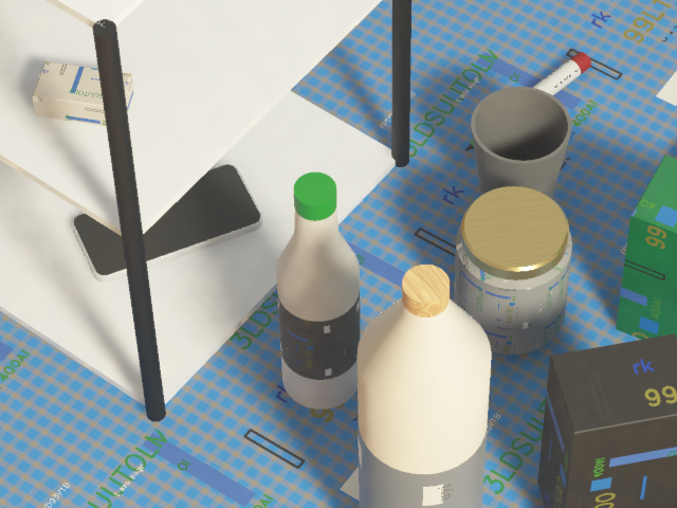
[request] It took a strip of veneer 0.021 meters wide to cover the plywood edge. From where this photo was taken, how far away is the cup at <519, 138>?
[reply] 1.96 meters
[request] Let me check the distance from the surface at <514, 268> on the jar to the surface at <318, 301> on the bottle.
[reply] 0.15 meters
